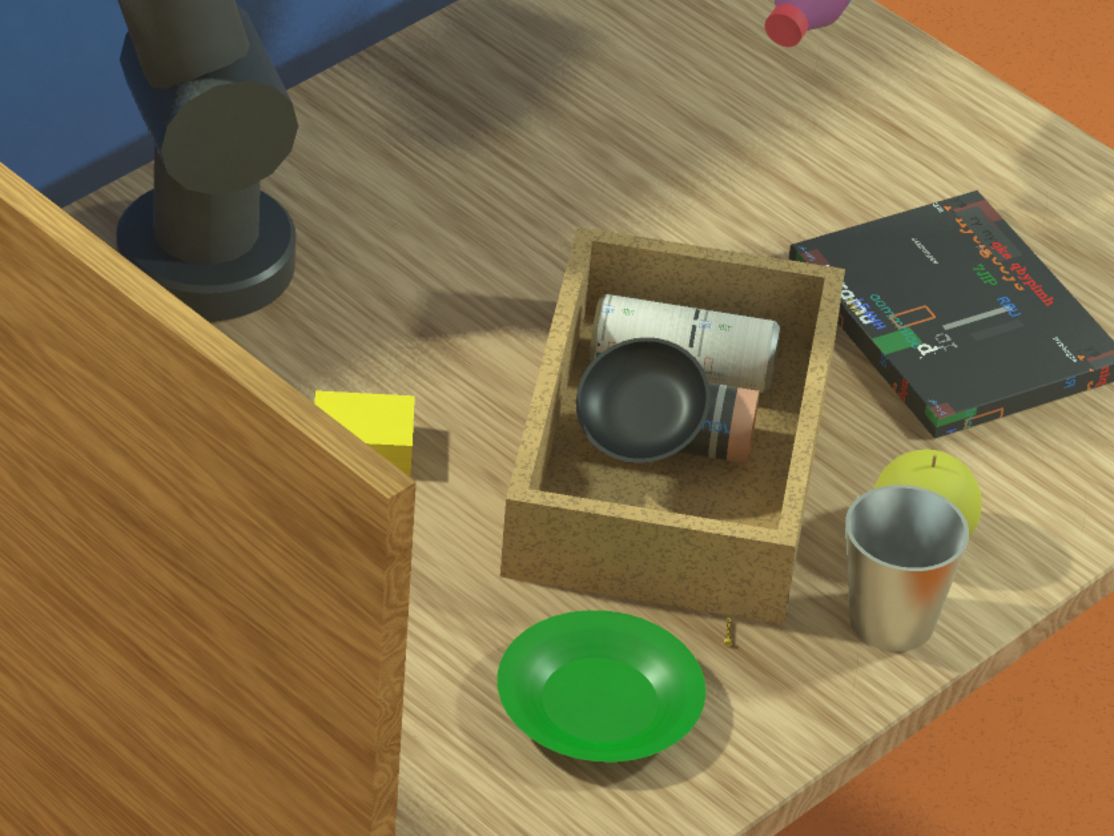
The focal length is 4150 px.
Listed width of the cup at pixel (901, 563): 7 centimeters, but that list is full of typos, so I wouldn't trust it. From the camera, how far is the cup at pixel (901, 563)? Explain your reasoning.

Physical size ~ 7.4 cm
Edges: (848, 567), (957, 567)
Size in the image = 957 - 848 = 109 px
Distance = focal length * physical size / size in the image = 4150 * 7.4 / 109 = 281.7 cm
